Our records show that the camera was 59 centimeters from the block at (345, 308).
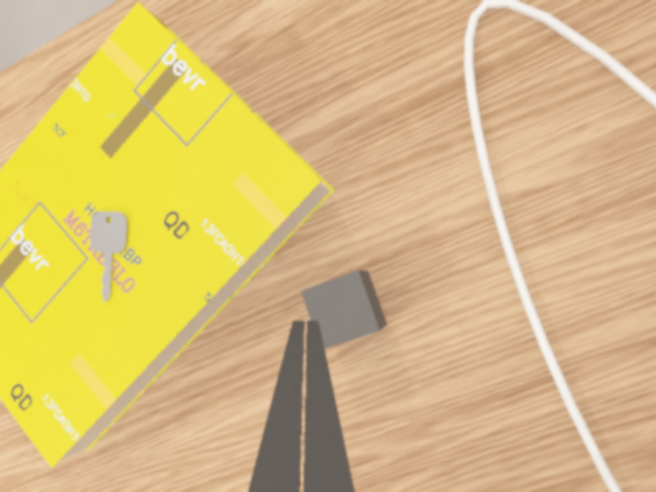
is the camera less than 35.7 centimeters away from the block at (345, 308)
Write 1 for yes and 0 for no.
0

